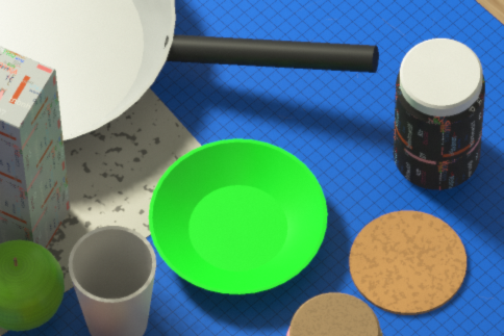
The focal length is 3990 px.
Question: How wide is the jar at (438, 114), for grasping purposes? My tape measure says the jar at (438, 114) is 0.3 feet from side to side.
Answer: You said it's 0.3 feet.

